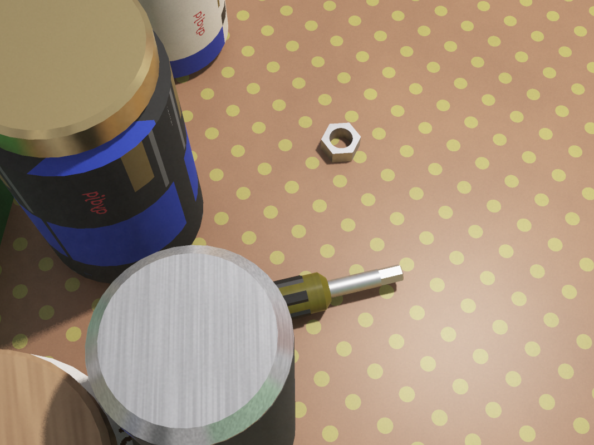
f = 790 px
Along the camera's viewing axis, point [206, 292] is 201 mm out.
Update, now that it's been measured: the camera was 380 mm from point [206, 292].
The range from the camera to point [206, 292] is 380 mm.
